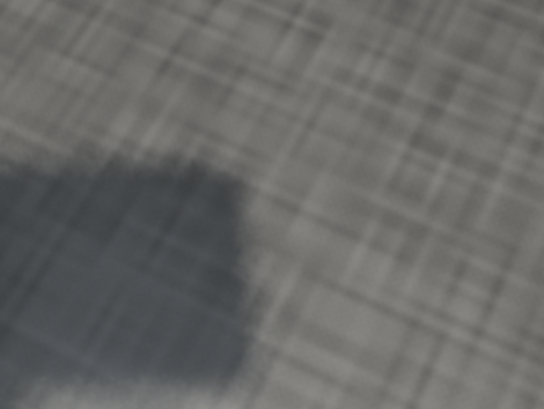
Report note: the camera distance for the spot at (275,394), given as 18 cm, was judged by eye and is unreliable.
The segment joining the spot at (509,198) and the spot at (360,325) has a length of 4.2 cm.
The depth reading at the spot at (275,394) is 15.1 cm.
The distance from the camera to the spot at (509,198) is 17.1 cm.
